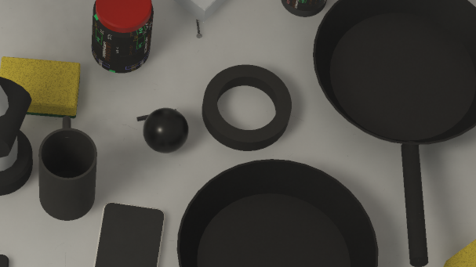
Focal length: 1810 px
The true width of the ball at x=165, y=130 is 6 centimeters.
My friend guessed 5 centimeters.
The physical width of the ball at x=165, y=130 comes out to 6 centimeters.
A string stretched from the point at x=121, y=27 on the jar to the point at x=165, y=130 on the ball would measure 14 centimeters.
